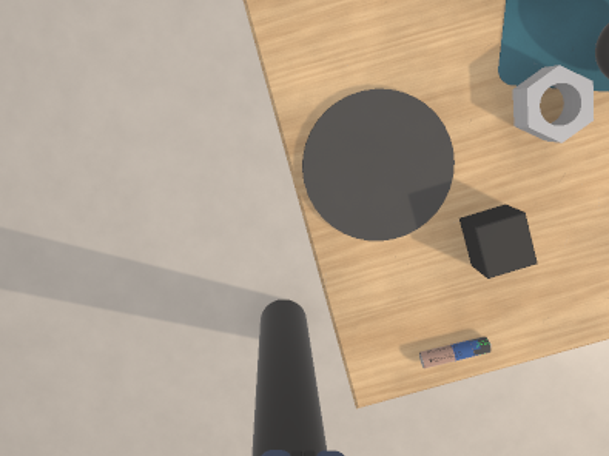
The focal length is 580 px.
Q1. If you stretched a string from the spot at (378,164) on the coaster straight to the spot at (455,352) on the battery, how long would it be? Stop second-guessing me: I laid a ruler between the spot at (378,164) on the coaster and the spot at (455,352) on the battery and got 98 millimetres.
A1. 98 millimetres

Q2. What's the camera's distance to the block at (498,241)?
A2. 254 millimetres

